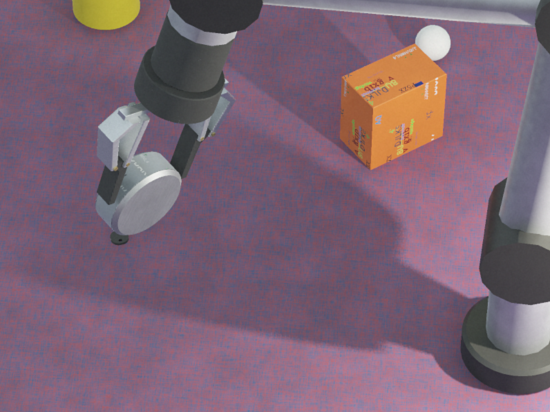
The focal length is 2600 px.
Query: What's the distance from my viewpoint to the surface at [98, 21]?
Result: 2.94 m
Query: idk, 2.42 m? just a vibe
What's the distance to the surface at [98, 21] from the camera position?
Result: 2.94 m
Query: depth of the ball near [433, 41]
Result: 2.9 m
